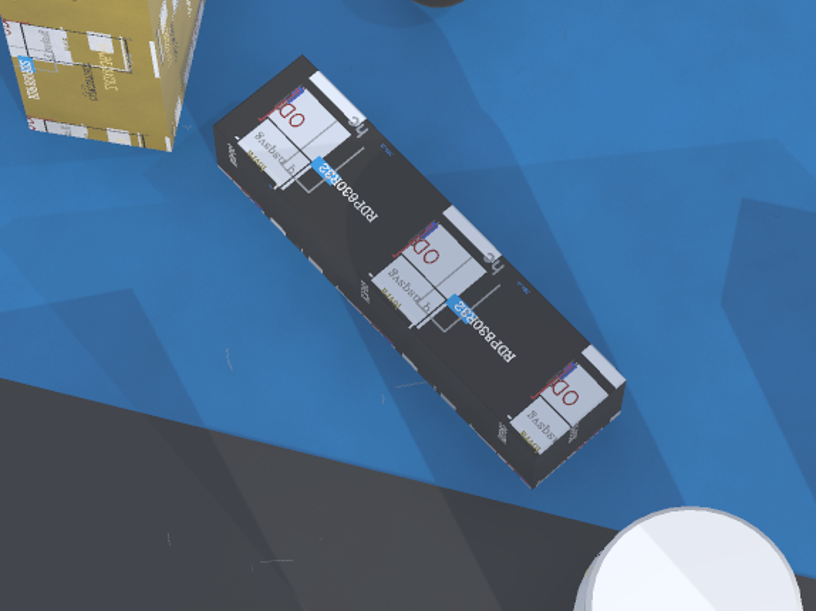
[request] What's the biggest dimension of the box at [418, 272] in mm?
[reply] Around 181 millimetres
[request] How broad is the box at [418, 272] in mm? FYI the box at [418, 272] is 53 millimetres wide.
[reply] 53 millimetres
